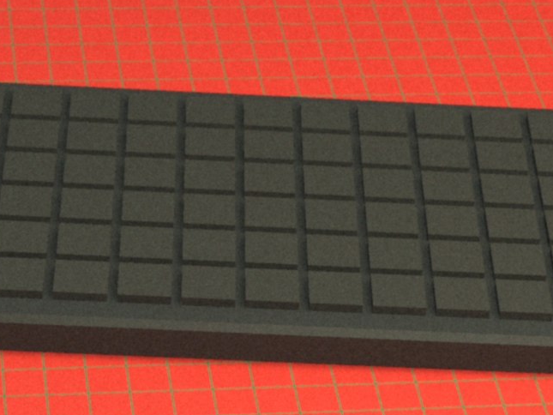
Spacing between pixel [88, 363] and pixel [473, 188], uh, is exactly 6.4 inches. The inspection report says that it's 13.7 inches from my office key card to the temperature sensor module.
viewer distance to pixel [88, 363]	32.6 inches.
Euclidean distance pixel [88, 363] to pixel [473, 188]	6.4 inches.
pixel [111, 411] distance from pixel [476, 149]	7.4 inches.
